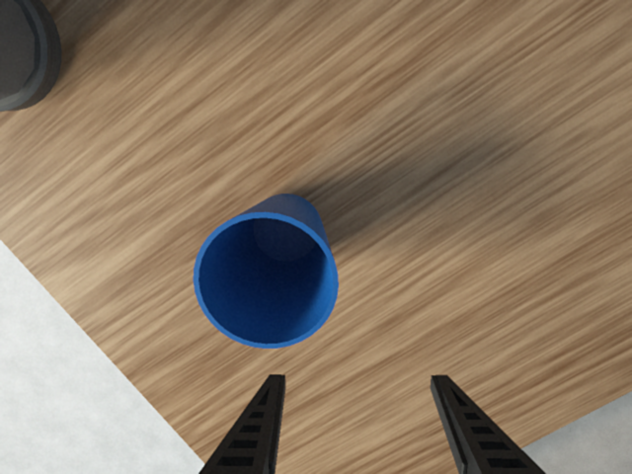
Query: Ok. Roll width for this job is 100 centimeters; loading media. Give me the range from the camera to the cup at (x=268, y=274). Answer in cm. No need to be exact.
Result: 34
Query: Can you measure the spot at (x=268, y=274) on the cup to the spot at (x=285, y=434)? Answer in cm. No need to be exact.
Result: 16
